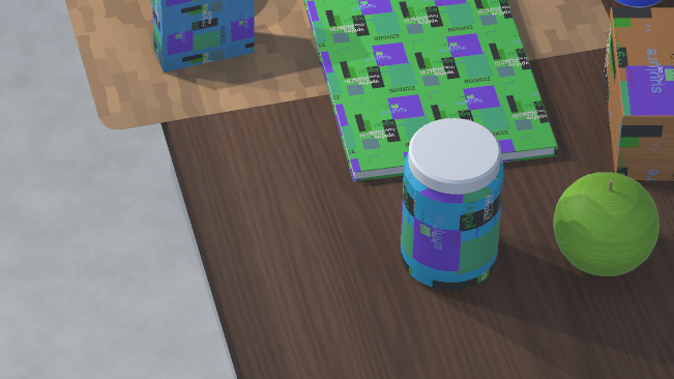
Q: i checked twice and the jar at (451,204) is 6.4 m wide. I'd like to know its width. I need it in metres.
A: Roughly 0.07 m. The 6.4 m figure must have the wrong number or unit.
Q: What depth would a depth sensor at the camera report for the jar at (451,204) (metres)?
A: Approximately 2.35 m.
